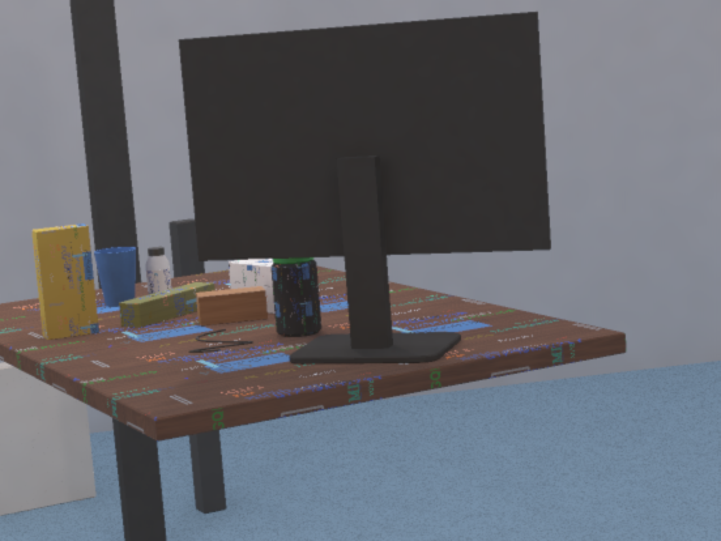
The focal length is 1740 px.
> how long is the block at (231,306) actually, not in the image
~0.11 metres
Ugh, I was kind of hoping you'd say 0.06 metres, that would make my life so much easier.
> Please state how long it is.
~0.11 metres
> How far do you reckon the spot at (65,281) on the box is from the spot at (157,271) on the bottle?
~0.32 metres
